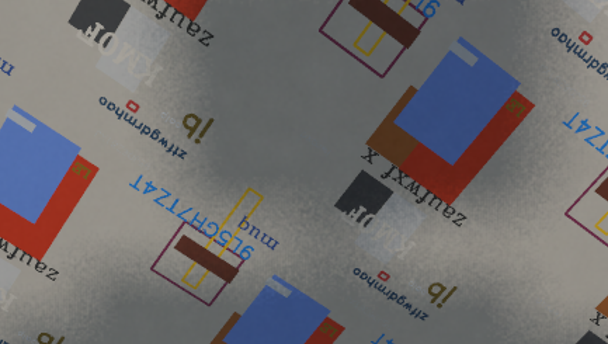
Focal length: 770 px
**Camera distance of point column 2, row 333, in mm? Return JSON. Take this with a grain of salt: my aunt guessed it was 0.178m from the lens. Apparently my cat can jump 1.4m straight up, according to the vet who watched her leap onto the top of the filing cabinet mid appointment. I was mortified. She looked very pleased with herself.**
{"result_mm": 170}

